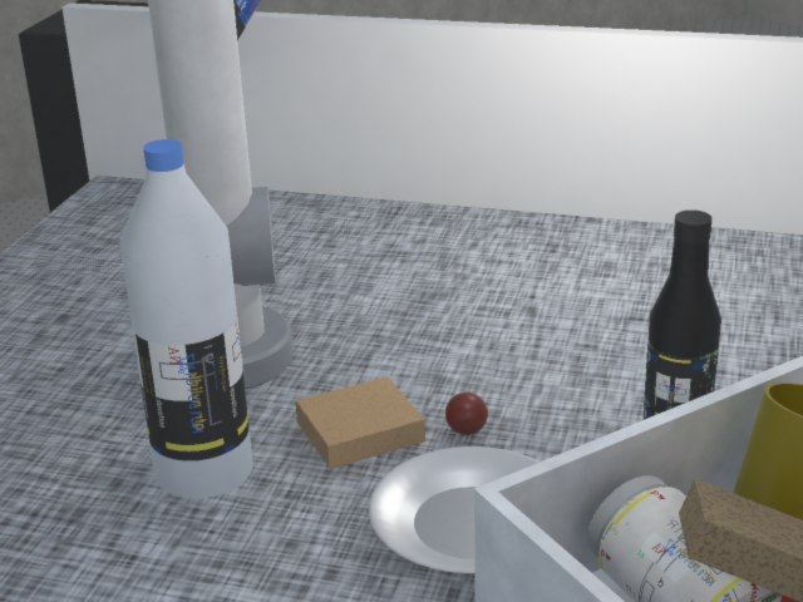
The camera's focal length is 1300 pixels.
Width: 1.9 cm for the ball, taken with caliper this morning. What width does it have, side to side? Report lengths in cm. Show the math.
Actual size = 1.9 cm (as stated)
There's nothing to calculate: the width is 1.9 cm.
